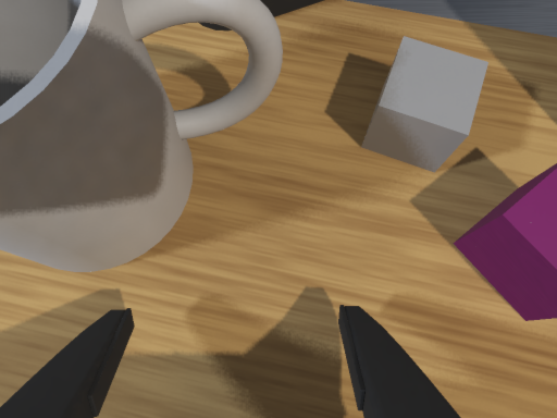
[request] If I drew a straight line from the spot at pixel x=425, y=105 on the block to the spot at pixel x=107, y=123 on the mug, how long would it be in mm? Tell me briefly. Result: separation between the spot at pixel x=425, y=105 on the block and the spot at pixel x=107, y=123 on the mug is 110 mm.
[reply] Based on your figure, 110 mm.
